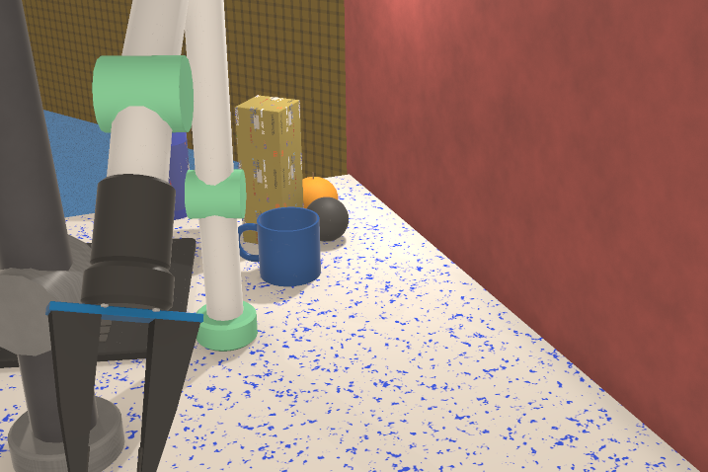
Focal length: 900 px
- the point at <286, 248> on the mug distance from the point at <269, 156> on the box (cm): 15.5
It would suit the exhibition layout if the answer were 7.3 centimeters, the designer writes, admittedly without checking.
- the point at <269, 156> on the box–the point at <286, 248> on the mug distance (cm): 15.5
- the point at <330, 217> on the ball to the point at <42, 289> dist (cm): 58.5
